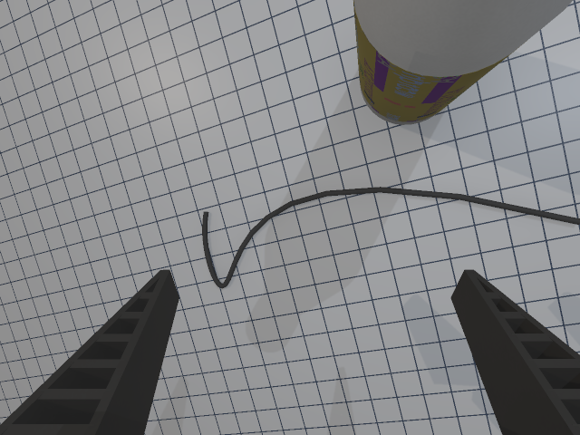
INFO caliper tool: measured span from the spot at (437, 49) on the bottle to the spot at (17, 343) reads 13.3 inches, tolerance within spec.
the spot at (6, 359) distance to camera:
10.5 inches
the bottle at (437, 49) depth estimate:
2.8 inches
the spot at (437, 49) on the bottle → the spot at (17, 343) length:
13.3 inches
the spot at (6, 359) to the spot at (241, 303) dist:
8.3 inches
